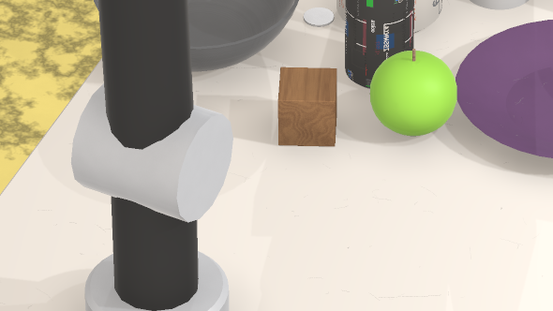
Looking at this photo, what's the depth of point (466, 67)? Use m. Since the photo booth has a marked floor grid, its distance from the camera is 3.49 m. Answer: 3.49 m
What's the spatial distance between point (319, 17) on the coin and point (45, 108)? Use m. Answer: Approximately 1.4 m
